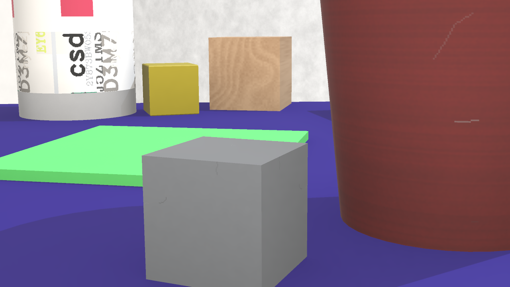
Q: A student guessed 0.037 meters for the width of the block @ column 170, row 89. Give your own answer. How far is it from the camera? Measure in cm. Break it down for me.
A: Physical size ≈ 3.4 cm
Edges: (143, 89), (198, 88)
Size in the image = √((198 - 143)² + (89 - 88)²) = 55 px
Focal length ≈ 670 px
Distance from the camera = focal length · physical size / size in the image = 670 · 3.4 / 55 = 41.4 cm
